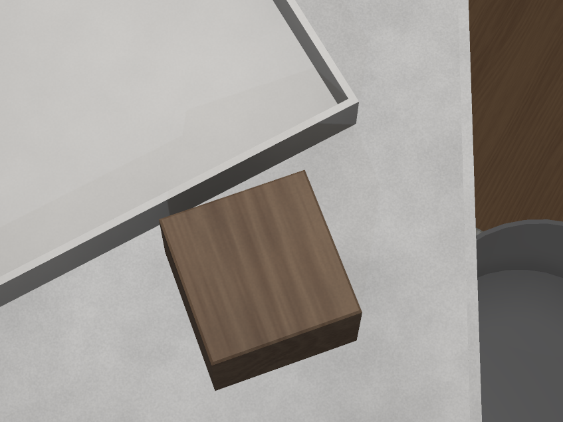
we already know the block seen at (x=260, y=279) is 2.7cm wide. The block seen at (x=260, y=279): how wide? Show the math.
Real size ≈ 2.7 cm, as given
So the width is 2.7 cm.
